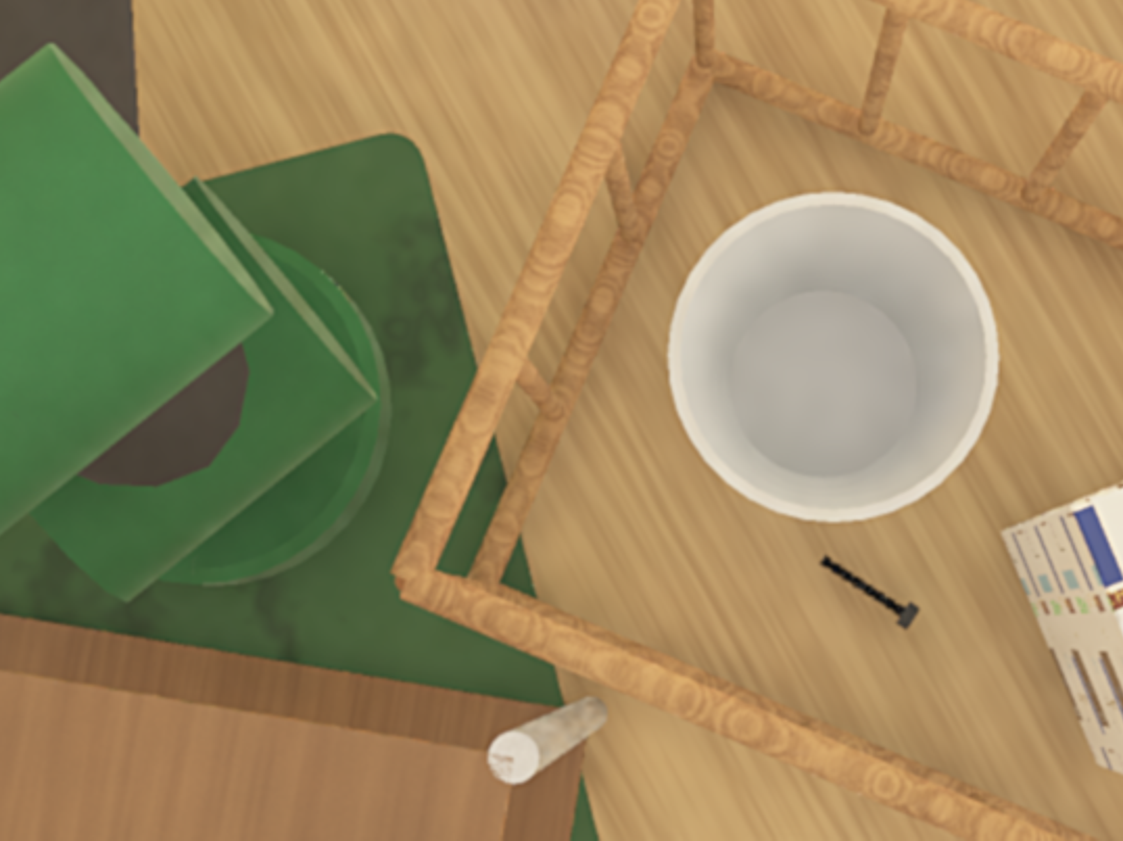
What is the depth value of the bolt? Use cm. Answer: approx. 87.8 centimetres
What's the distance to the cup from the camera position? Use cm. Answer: approx. 88.8 centimetres
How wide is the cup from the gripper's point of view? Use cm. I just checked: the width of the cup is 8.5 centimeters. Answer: 8.5 centimetres
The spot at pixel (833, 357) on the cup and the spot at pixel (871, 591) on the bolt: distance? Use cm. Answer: approx. 6.8 centimetres
